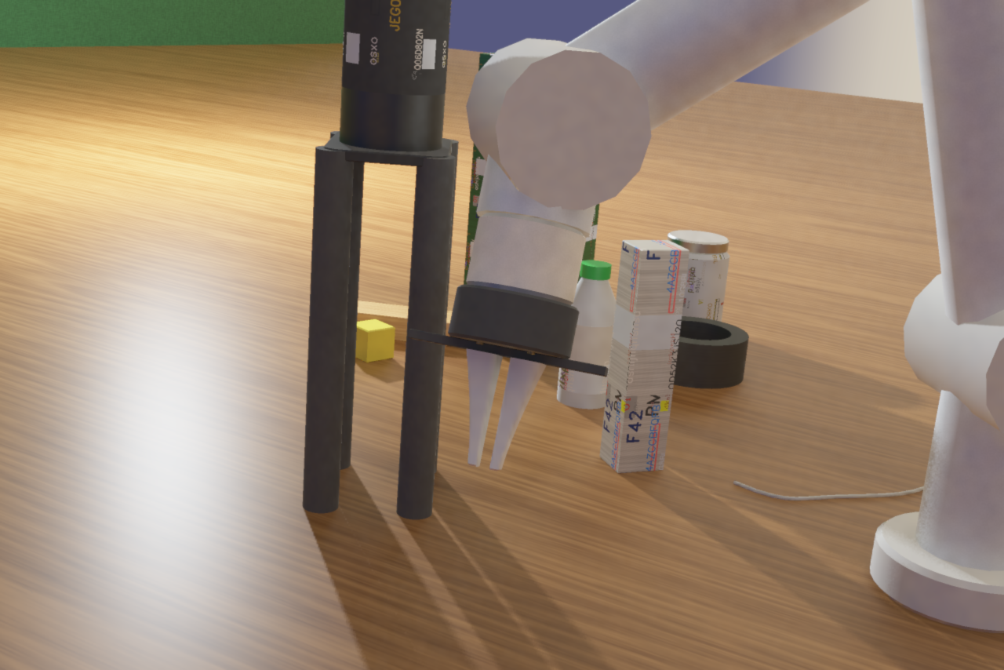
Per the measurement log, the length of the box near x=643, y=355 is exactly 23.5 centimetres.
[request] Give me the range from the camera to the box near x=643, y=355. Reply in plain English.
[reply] The depth is 124.2 centimetres.
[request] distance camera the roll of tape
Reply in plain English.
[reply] 155.1 centimetres from the camera.
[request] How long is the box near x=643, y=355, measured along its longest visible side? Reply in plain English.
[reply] No need to estimate: it's 23.5 centimetres.
